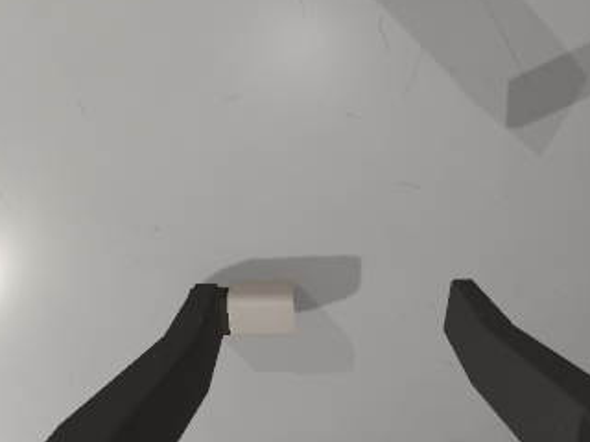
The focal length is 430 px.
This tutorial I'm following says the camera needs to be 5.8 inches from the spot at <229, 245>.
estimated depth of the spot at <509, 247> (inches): 7.1
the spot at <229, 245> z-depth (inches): 7
